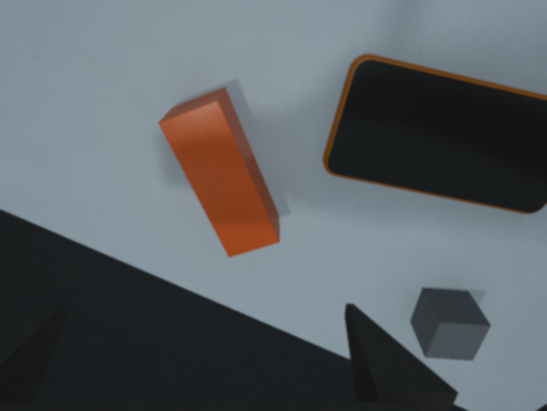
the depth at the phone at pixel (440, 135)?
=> 21.9 cm
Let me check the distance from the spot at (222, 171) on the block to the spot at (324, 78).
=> 7.8 cm
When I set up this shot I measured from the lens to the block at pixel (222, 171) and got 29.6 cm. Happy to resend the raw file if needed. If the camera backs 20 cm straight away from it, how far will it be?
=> 49.6 cm
